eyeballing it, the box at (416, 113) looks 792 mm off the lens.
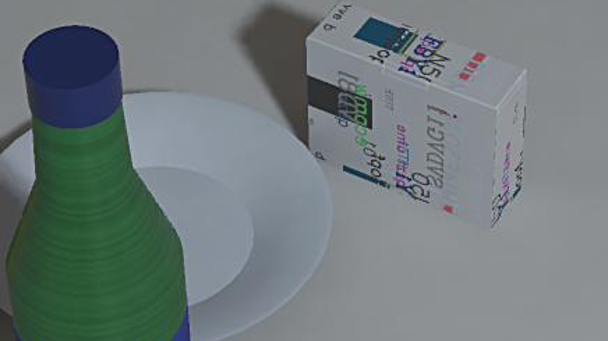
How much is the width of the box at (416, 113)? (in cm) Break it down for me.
Distance from the camera ≈ 100.7 cm
Edges: (306, 74), (522, 154)
Size in the image = √((522 - 306)² + (154 - 74)²) = 230 px
Focal length ≈ 2380 px
Physical size = distance from the camera × size in the image / focal length = 100.7 × 230 / 2380 = 9.7 cm
